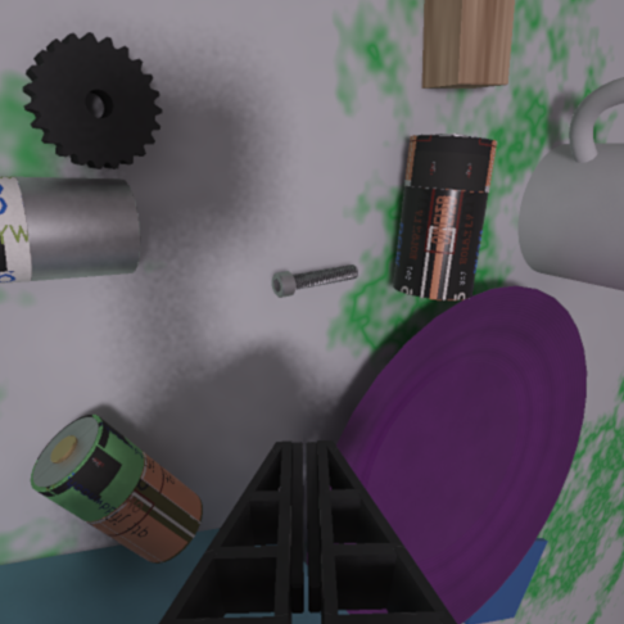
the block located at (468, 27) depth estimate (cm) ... 18.9
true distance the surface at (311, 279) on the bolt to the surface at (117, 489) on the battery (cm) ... 9.6
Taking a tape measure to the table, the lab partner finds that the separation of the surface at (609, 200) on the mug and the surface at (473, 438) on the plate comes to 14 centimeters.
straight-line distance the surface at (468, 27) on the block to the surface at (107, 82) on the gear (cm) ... 12.8
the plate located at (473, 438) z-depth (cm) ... 28.7
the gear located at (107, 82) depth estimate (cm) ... 13.8
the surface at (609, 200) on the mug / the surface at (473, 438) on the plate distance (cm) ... 14
